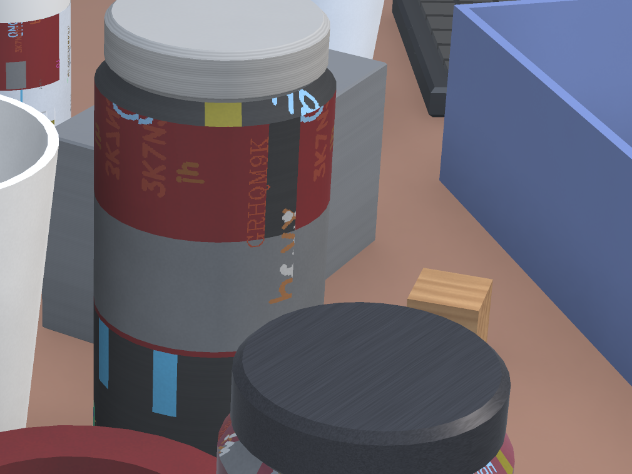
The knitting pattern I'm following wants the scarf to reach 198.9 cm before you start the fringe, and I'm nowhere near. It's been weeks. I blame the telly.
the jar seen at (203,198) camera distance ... 55.7 cm
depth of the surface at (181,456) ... 54.2 cm
